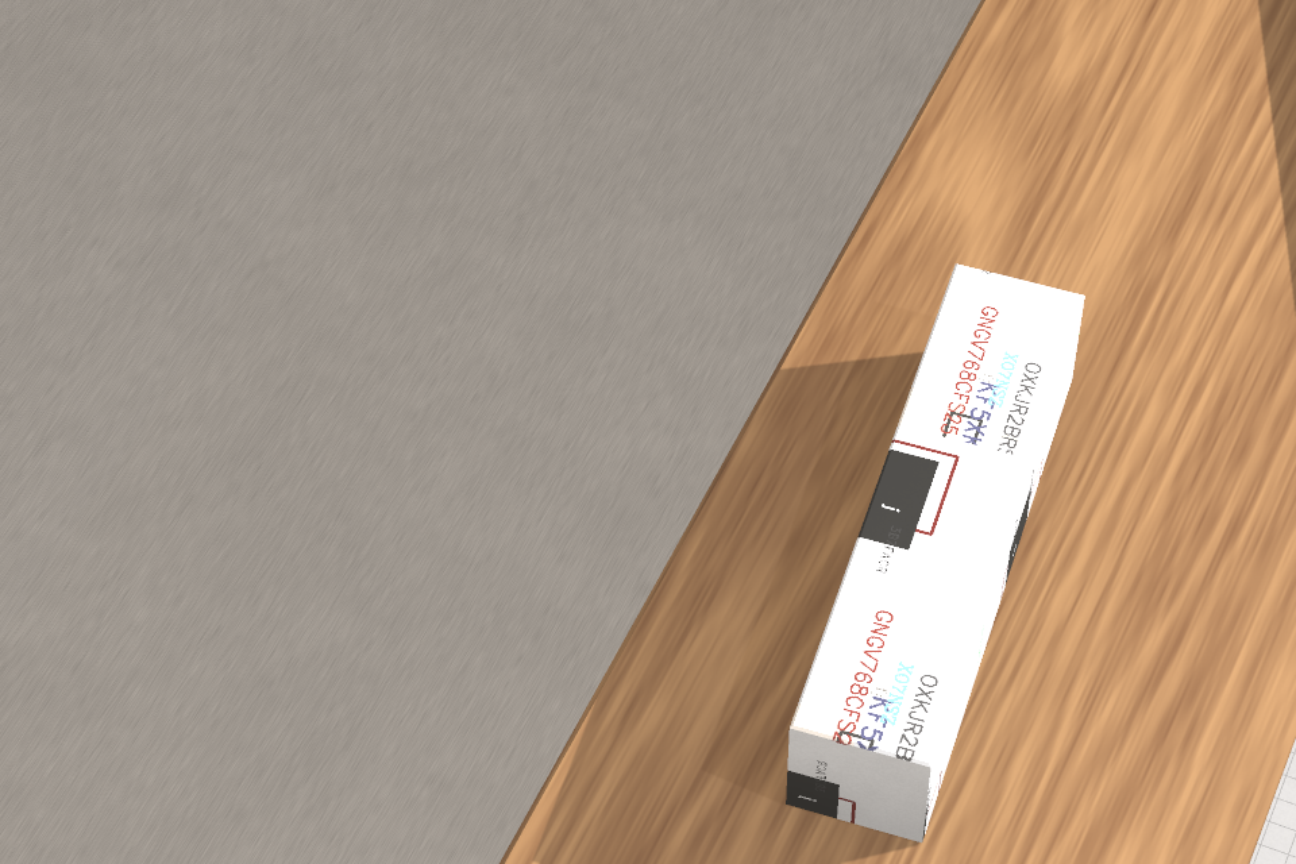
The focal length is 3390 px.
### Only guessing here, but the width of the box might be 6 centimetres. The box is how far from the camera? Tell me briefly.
Measured from the camera, the box is 96.9 centimetres away.

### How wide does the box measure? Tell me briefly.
The width of the box is 4.5 centimetres.

